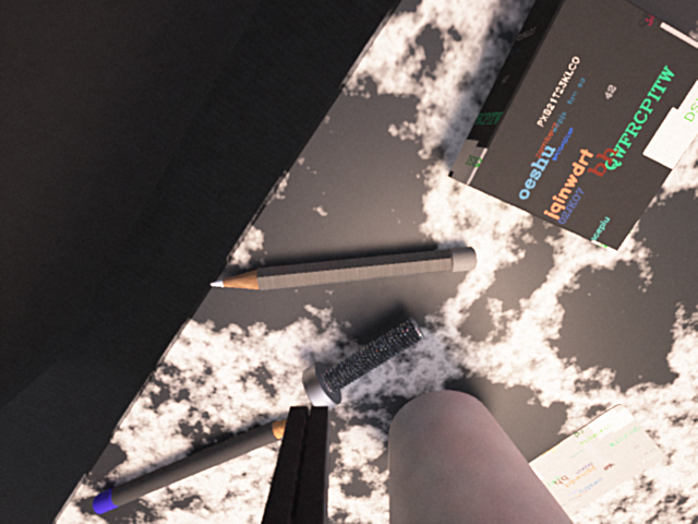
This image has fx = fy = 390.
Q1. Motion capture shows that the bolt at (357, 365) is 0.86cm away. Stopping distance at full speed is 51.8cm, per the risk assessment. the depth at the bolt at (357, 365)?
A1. I think there's been a mix-up: it looks like 18.4cm, not 0.86cm.

